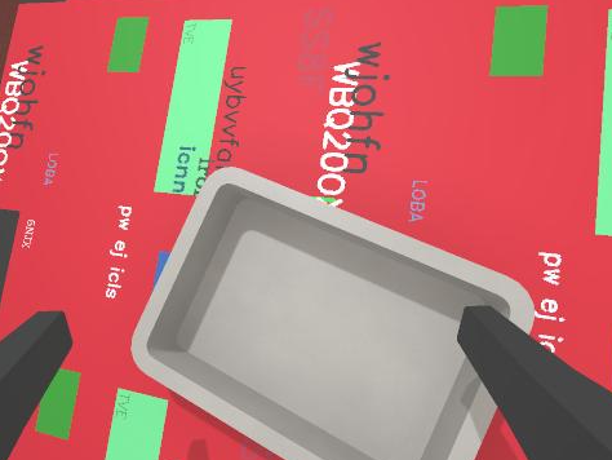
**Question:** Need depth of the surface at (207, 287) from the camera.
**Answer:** About 0.171m

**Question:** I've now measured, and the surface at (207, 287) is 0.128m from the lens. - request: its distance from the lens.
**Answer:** 0.128m

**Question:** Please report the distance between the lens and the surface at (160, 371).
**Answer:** About 0.106m

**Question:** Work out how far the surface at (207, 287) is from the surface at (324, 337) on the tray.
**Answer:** About 0.042m

